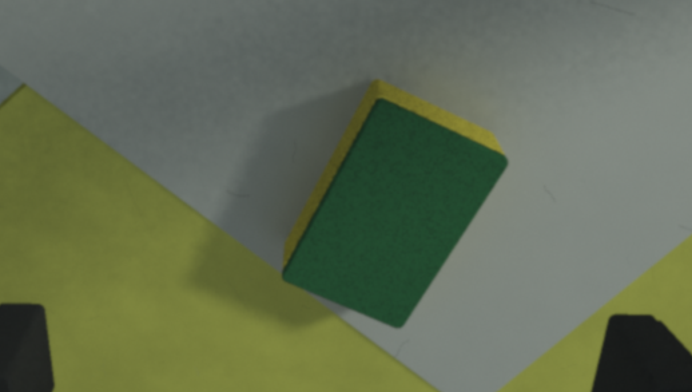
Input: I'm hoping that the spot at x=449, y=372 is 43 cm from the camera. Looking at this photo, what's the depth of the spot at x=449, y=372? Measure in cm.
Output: Approximately 45.7 cm
